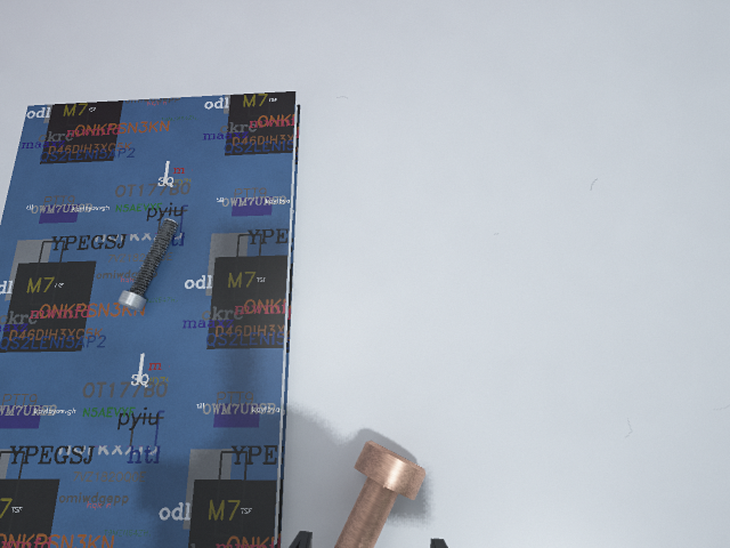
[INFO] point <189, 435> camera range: 26.1 cm.
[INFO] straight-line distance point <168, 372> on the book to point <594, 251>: 22.7 cm.
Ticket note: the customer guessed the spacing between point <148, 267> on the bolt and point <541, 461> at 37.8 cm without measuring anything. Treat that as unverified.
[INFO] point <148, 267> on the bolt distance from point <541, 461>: 21.5 cm.
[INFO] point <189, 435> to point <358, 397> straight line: 8.3 cm.
